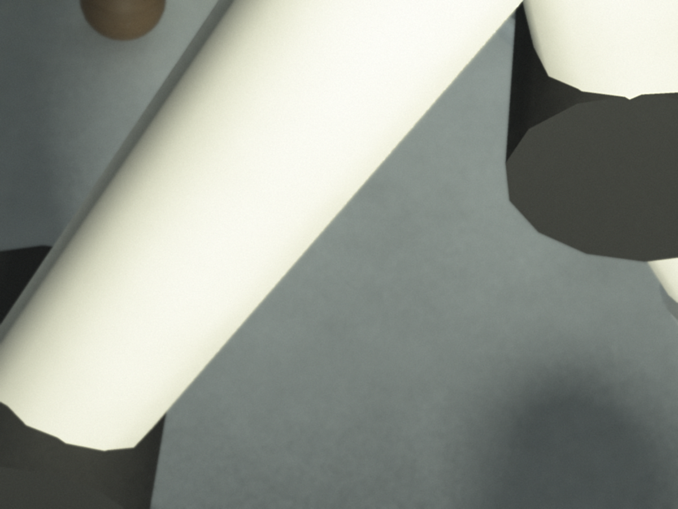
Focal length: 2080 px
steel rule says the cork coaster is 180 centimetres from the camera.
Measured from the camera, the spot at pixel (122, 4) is 94 centimetres away.
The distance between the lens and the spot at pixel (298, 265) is 91 centimetres.
